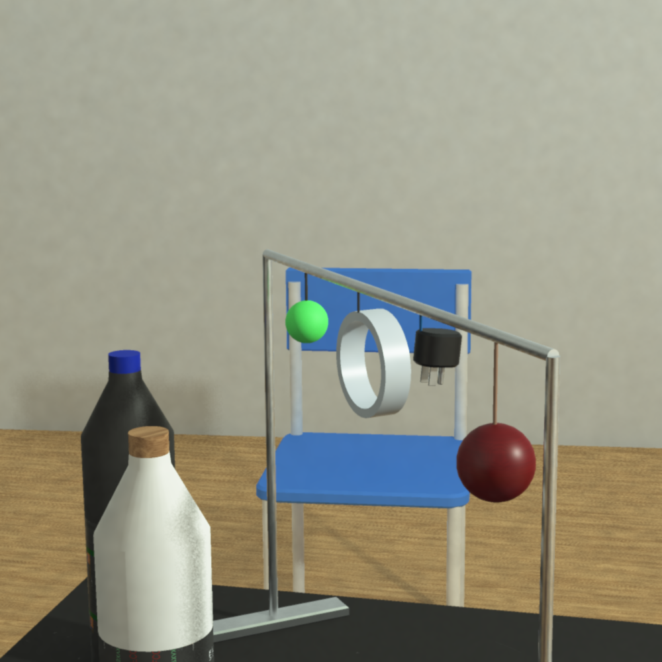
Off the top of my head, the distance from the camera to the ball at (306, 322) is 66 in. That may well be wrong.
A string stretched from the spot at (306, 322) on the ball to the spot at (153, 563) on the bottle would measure 12.6 in.
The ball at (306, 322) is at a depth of 47.9 in.
